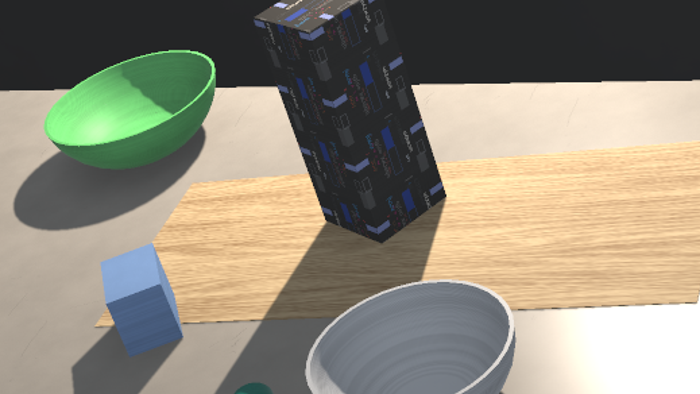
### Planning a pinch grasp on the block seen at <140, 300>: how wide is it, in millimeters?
around 50mm

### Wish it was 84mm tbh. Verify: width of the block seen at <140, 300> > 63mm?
no

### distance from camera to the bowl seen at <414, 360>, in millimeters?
around 1113mm

